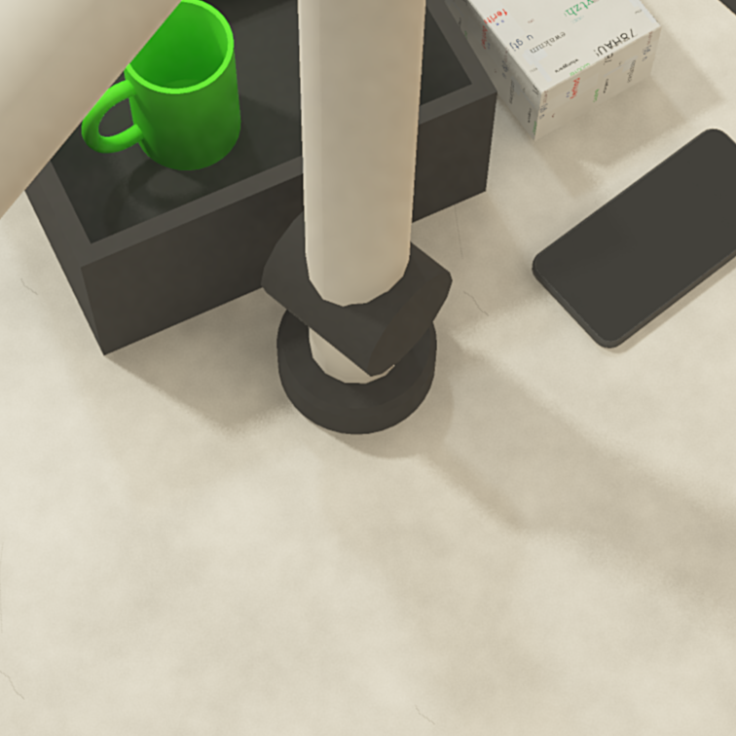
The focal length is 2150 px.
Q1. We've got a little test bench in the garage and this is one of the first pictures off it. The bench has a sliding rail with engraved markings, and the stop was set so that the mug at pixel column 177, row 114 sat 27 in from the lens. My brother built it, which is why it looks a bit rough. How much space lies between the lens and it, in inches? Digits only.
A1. 27

